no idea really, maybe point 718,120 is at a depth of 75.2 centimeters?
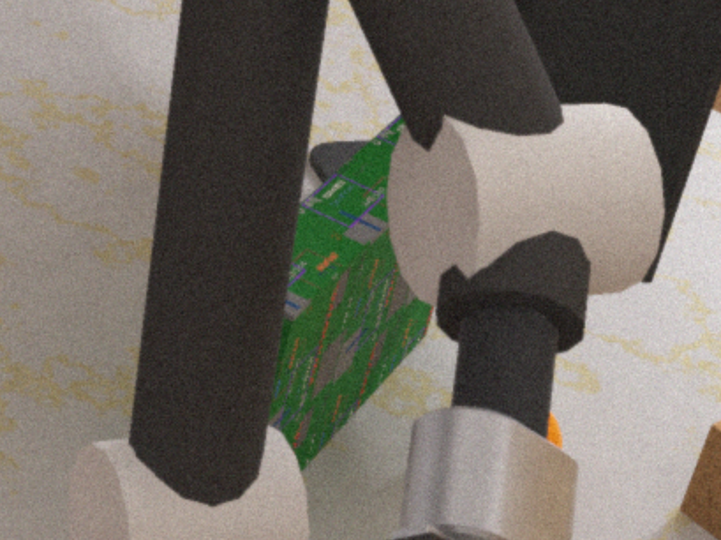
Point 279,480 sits 138.7 centimeters from the camera.
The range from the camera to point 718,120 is 232 centimeters.
